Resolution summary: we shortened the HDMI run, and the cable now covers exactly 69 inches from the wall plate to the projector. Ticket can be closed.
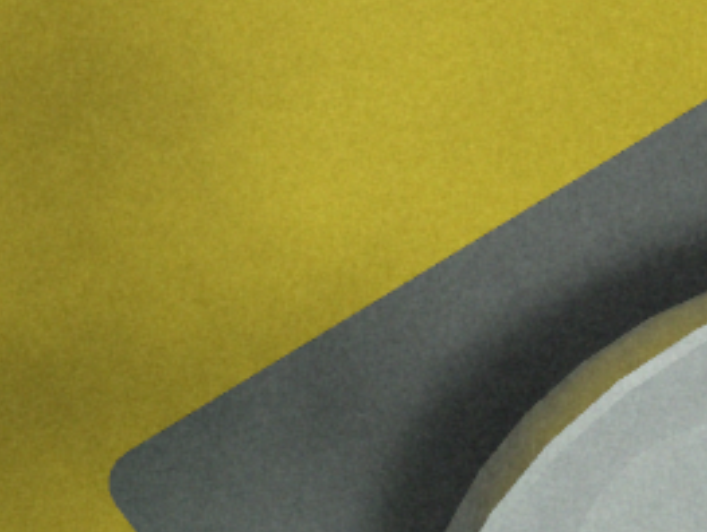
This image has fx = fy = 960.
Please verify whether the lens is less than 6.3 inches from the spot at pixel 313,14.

No.

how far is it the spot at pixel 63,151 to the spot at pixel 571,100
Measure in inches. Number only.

4.7

